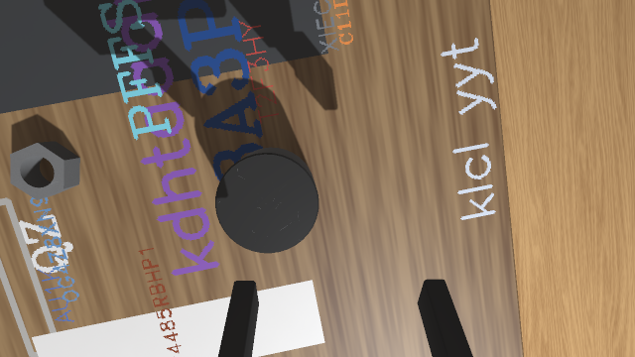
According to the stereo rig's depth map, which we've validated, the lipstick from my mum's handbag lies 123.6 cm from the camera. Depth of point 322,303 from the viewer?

21.2 cm

